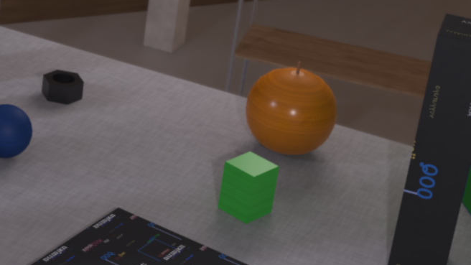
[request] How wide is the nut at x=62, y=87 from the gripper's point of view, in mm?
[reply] About 36 mm
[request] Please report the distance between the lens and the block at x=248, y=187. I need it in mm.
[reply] About 989 mm
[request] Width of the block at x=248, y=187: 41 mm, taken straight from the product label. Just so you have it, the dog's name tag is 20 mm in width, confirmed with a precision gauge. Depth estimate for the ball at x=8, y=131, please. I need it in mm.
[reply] About 1027 mm
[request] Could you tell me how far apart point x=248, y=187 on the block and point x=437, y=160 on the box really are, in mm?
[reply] About 145 mm
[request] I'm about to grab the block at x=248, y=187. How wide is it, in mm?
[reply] 41 mm
